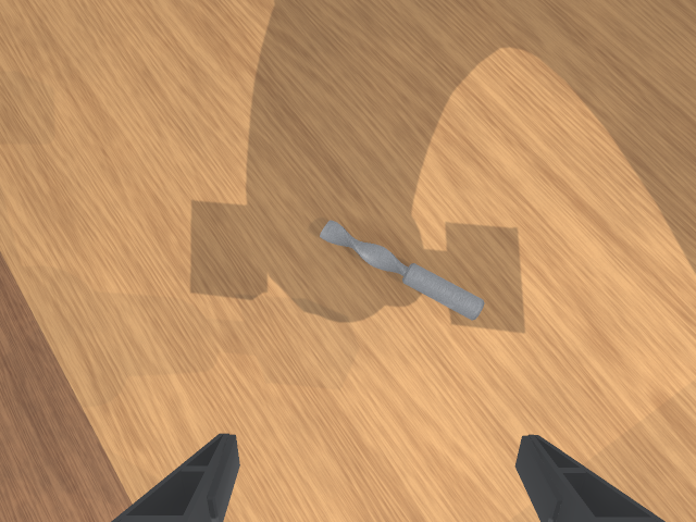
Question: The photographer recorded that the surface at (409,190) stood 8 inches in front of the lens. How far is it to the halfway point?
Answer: 4 inches.

